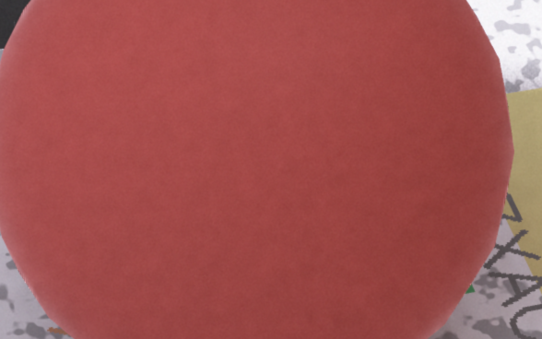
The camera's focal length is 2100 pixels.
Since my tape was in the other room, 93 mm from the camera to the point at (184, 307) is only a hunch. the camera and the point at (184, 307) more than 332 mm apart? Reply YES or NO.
NO
